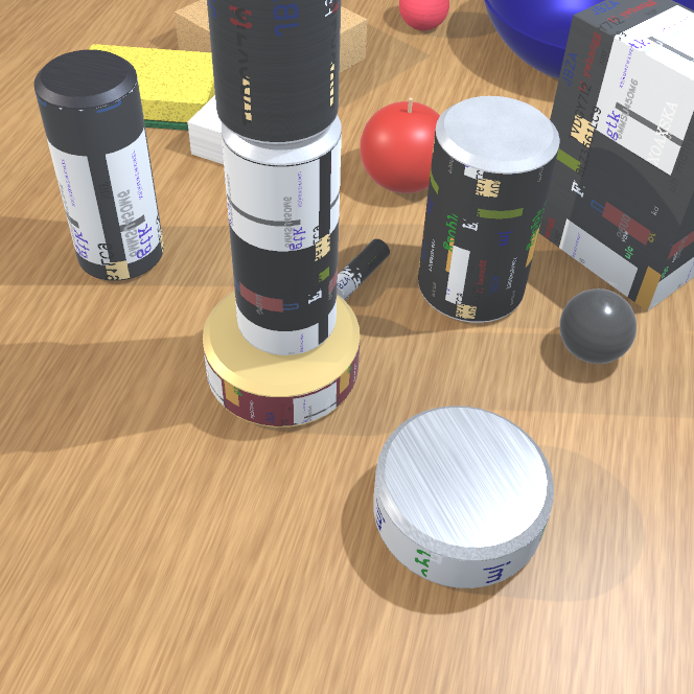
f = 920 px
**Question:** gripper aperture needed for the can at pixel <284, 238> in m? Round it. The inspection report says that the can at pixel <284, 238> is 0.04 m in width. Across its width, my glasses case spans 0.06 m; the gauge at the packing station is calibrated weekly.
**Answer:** 0.04 m

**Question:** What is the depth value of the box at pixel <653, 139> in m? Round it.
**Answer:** 0.39 m

